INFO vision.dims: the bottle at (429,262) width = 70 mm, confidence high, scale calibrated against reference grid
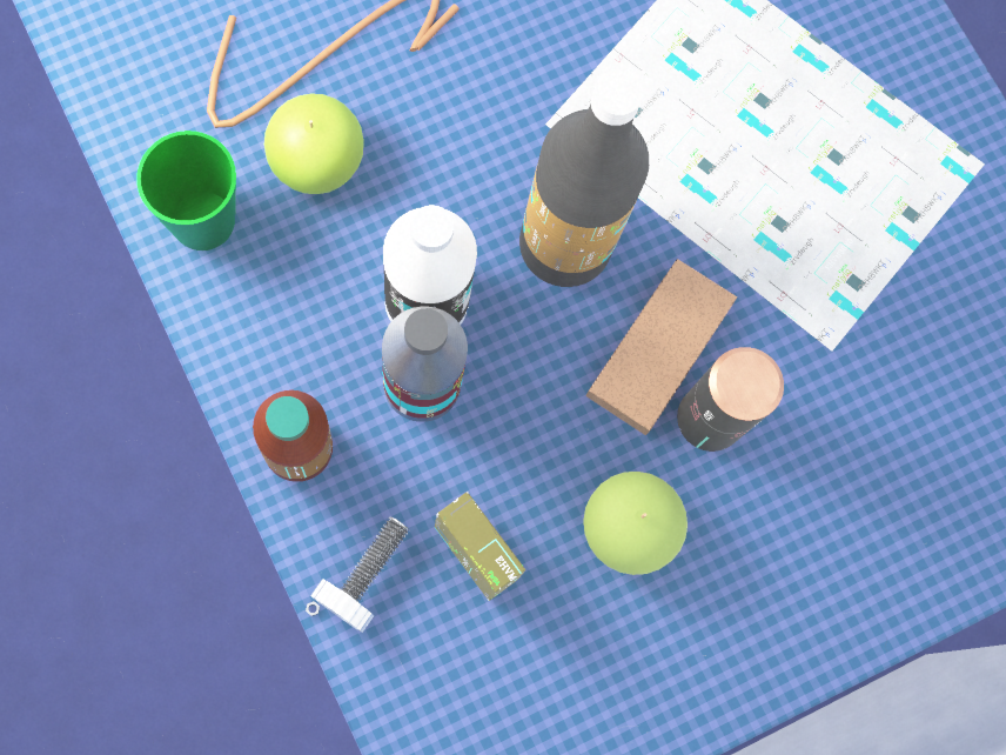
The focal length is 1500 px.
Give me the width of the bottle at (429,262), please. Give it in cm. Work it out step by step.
True size = 7.0 cm, as given
Answer: 7.0 cm
